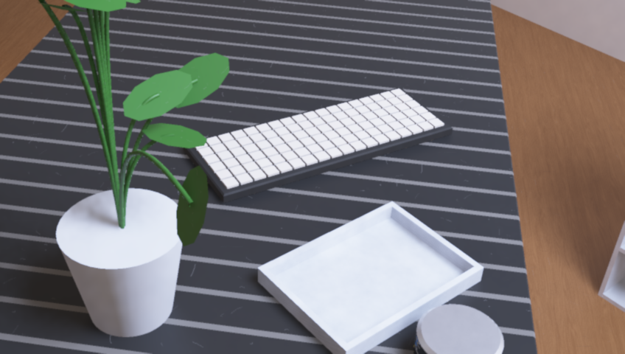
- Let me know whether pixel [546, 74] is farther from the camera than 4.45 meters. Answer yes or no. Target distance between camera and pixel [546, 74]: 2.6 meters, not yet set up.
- no
